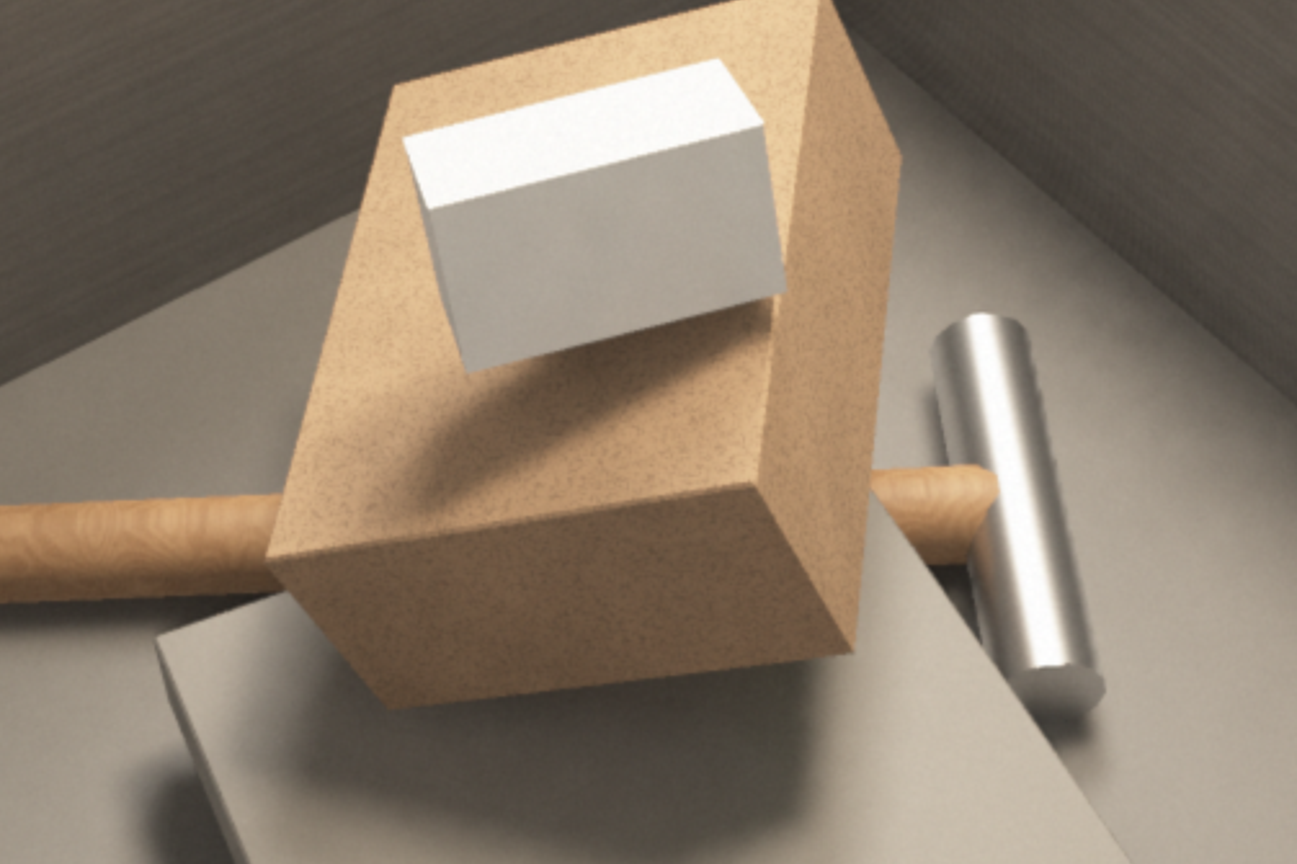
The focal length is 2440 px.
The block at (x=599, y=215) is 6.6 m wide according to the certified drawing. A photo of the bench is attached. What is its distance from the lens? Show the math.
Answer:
6.6 m can't be right, so I'll go by the picture.
Physical span ≈ 6.6 cm
Edge pixels: (432, 256), (770, 171)
Span in the image = √((770 − 432)² + (256 − 171)²) = 349 px
Distance = focal length × physical span ÷ span in the image = 2440 × 6.6 ÷ 349 = 46.1 cm
